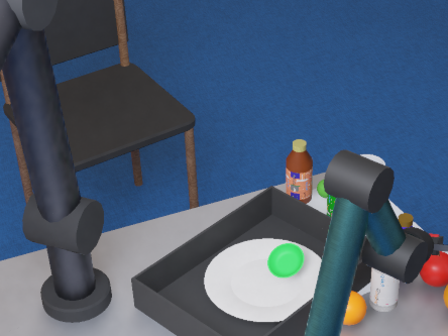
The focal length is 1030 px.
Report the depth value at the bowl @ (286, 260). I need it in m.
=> 2.1 m
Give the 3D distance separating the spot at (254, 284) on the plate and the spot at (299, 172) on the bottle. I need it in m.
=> 0.29 m
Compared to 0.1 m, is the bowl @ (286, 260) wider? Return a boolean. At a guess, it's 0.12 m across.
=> false
